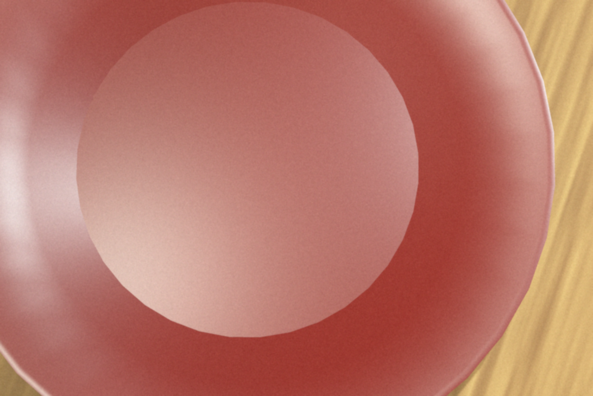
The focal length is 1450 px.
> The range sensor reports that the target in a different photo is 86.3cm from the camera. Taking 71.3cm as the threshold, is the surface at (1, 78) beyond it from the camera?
No.
